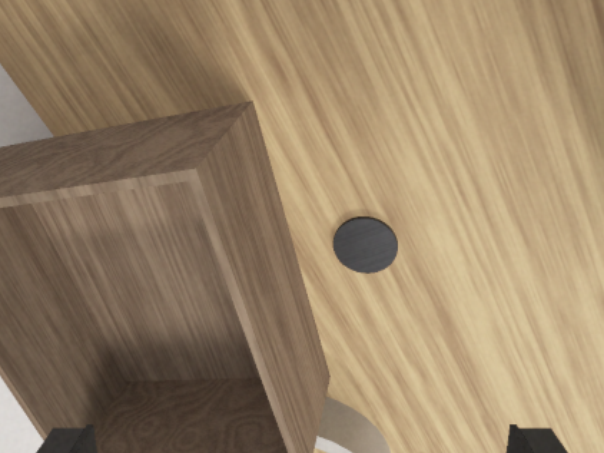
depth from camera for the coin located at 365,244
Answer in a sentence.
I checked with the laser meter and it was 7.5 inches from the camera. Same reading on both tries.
The camera is 7.5 inches from the coin located at 365,244.
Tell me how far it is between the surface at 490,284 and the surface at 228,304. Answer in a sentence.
I get 3.7 inches.
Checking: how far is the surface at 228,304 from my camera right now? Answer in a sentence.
The camera is 8.5 inches from the surface at 228,304.
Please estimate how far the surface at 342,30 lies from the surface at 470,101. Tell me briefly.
1.6 inches
